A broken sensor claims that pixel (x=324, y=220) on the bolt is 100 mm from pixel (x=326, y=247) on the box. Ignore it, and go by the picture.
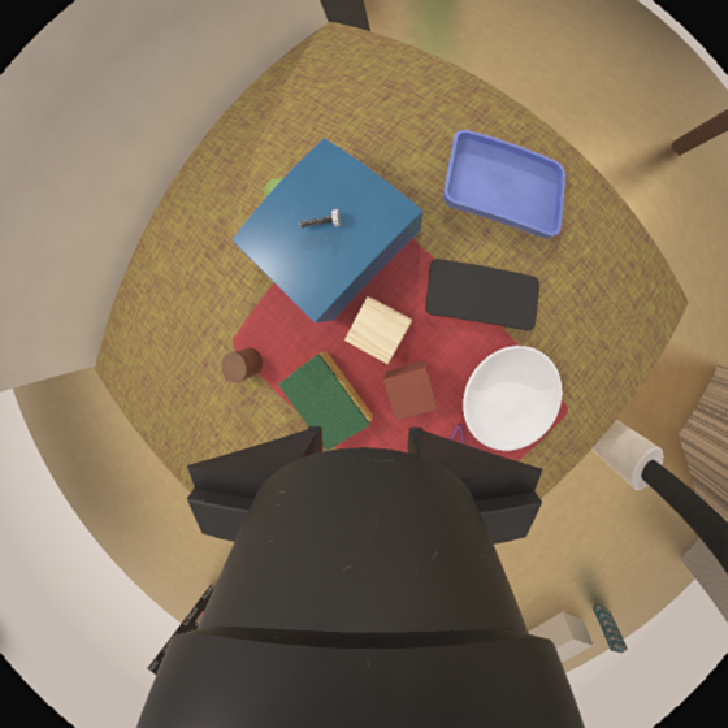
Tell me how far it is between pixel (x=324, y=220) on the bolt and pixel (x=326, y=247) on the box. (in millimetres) Around 31 mm.
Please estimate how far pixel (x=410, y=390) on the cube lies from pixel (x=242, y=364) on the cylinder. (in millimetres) About 222 mm apart.
